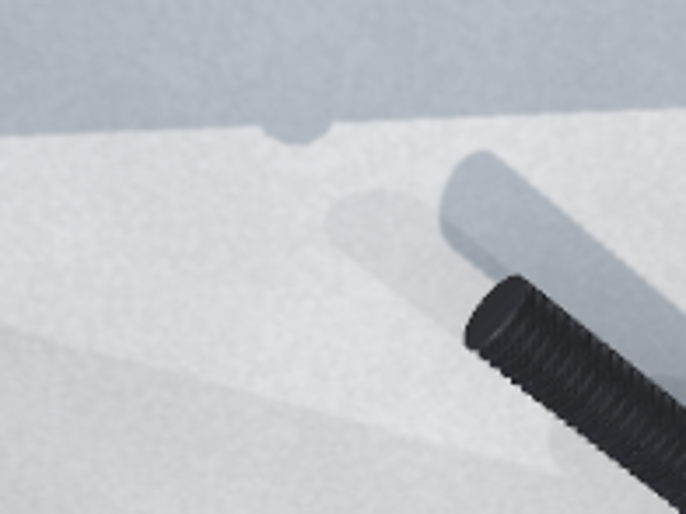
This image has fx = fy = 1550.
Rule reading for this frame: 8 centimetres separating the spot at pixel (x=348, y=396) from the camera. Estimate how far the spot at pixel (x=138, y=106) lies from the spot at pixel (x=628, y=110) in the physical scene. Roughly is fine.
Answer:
About 2 centimetres.
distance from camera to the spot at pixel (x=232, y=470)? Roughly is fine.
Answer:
About 8 centimetres.
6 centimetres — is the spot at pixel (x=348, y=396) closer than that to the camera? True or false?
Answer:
False.
